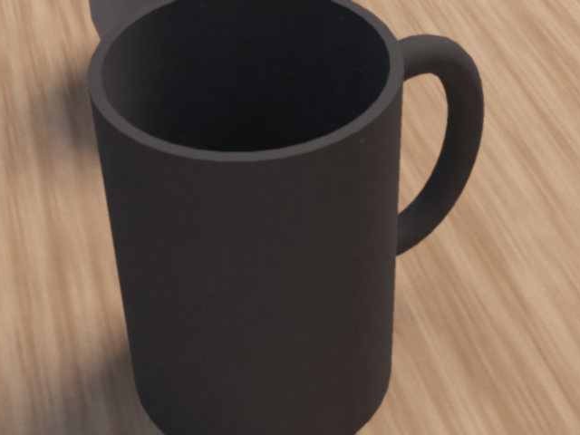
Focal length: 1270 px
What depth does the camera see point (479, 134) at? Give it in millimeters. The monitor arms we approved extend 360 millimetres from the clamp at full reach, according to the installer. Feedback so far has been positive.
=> 340
